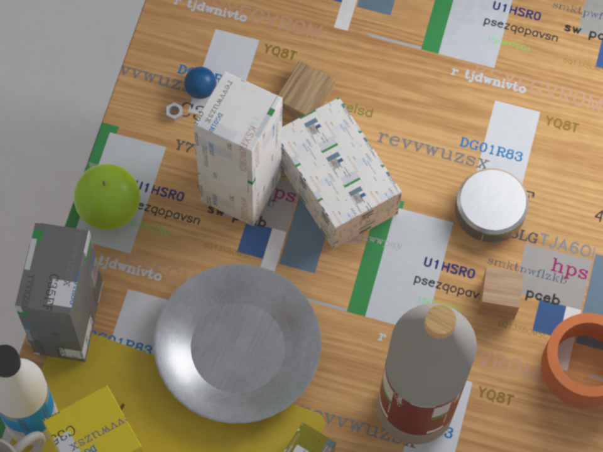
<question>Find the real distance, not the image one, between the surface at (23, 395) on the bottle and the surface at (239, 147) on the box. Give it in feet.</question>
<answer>The distance is about 1.1 feet.</answer>
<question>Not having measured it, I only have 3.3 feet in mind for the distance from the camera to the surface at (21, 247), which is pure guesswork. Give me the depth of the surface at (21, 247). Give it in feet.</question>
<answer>About 9.4 feet.</answer>
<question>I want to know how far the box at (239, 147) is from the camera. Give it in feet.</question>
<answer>6.1 feet from the camera.</answer>
